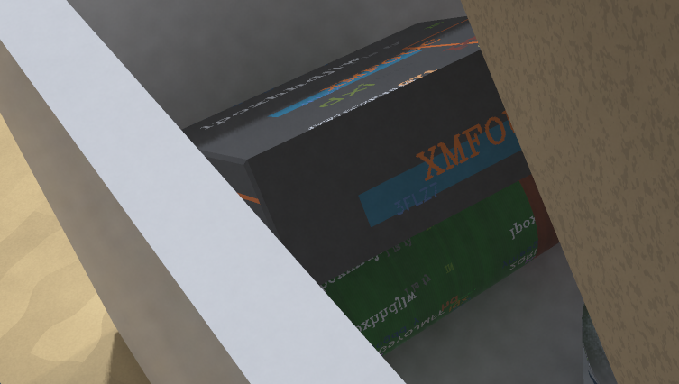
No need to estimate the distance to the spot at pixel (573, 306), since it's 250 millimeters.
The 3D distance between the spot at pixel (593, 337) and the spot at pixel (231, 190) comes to 133 millimeters.
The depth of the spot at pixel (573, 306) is 250 millimeters.
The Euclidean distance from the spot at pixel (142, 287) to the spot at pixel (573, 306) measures 149 millimeters.
